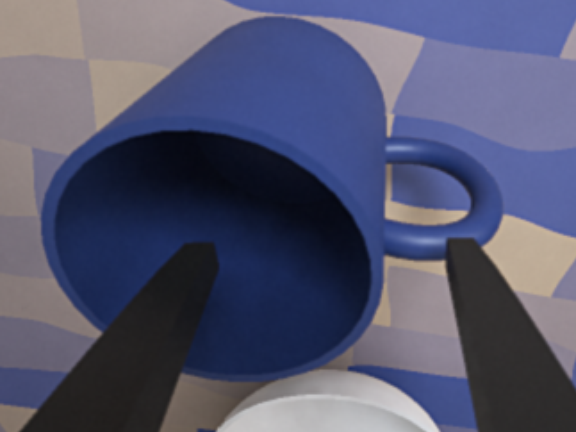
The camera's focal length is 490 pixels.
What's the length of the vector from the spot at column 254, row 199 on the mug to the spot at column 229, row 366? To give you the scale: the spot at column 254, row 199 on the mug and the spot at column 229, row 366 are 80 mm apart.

80 mm

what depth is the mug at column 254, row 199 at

203 mm

